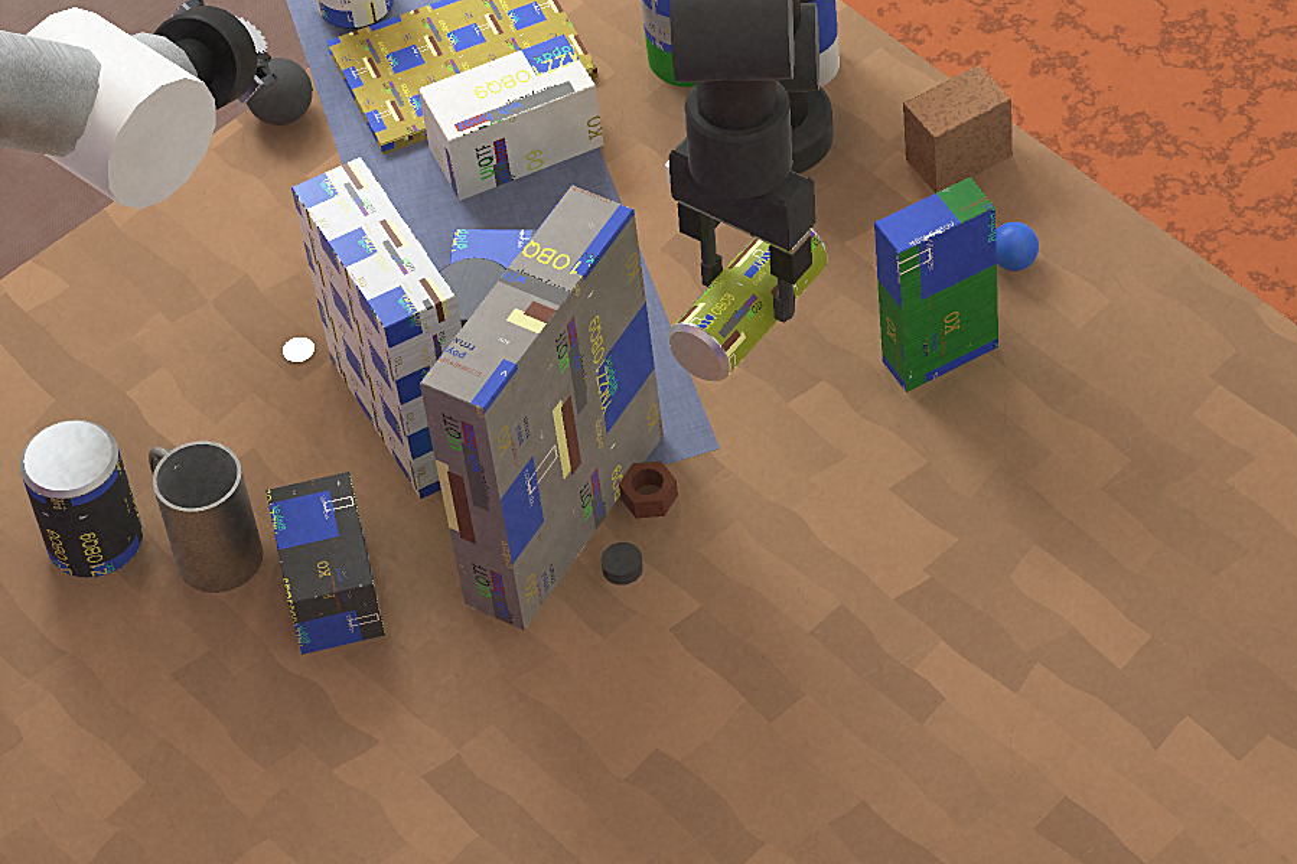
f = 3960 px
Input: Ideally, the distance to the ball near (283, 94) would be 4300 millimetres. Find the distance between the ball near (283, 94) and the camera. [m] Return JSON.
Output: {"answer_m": 3.29}
